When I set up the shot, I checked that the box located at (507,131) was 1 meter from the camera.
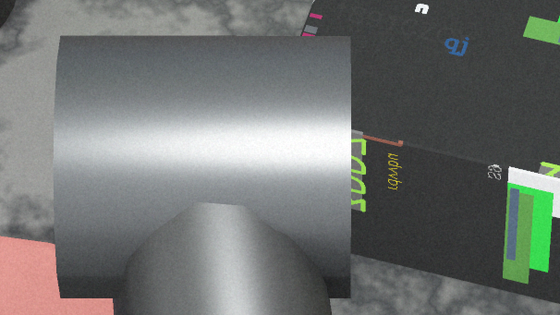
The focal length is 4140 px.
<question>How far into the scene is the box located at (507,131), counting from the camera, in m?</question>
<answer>1</answer>
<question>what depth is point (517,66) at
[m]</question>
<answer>1.01</answer>
